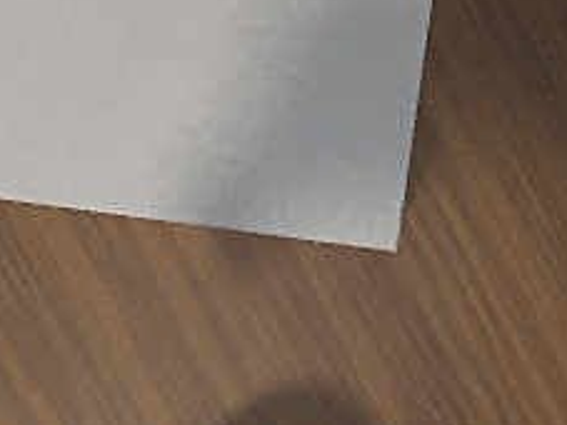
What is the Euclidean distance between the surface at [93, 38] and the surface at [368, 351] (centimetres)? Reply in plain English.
Roughly 12.3 centimeters in a straight line.
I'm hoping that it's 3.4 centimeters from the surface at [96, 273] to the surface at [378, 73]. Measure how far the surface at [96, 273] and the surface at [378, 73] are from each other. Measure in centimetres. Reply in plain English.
About 10.8 centimeters apart.
